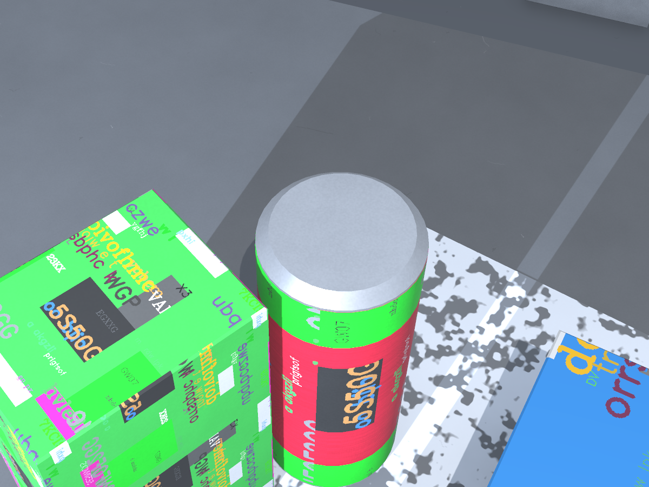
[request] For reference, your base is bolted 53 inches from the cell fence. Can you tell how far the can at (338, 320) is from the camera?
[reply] 11.9 inches
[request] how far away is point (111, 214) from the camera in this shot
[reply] 12.4 inches
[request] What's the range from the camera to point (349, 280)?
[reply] 11.8 inches
